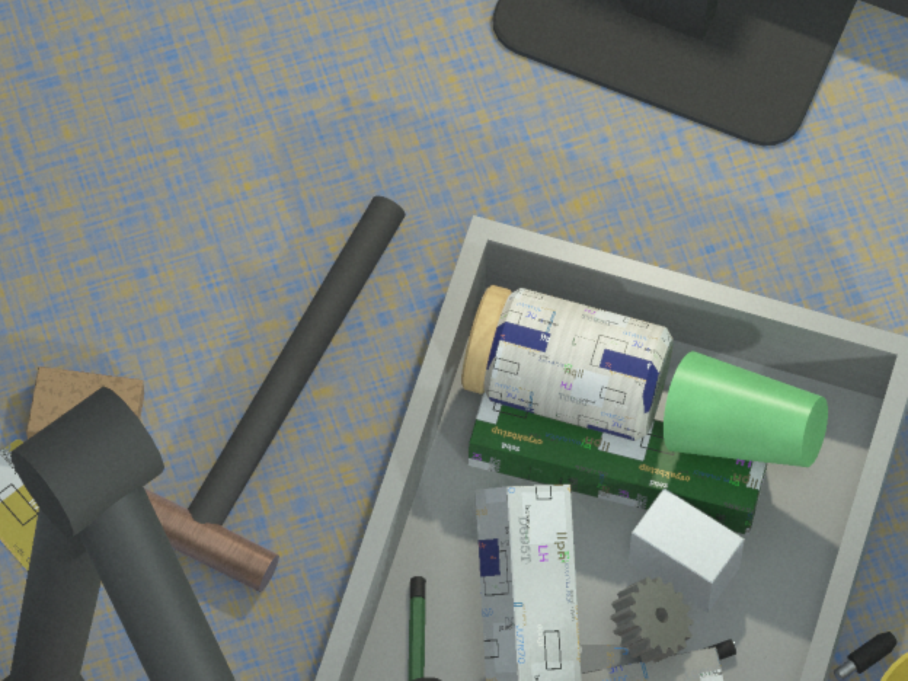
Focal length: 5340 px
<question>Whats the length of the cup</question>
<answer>roughly 10 cm</answer>
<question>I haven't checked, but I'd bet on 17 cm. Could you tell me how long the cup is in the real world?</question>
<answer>roughly 10 cm</answer>
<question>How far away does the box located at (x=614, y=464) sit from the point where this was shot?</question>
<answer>roughly 340 cm</answer>
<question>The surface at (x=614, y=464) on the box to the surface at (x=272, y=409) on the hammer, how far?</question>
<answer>roughly 22 cm</answer>
